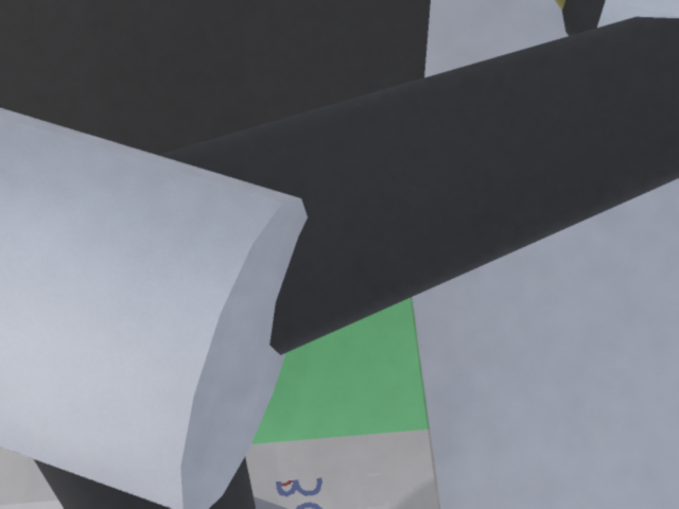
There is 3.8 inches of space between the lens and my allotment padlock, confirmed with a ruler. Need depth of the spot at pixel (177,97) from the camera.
32.2 inches
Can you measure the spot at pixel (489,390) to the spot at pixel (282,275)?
50.6 inches
